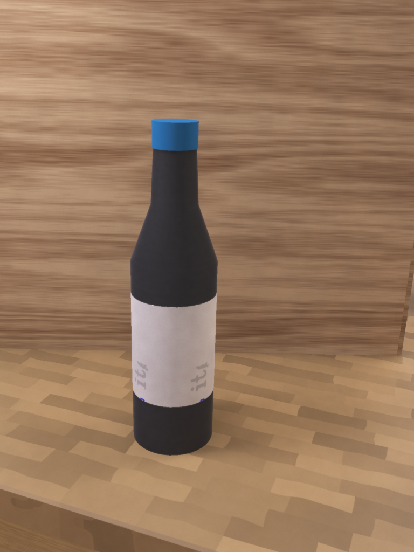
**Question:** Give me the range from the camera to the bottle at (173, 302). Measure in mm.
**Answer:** 382 mm.

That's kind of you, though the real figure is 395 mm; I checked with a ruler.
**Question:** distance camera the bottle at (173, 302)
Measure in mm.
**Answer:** 395 mm.

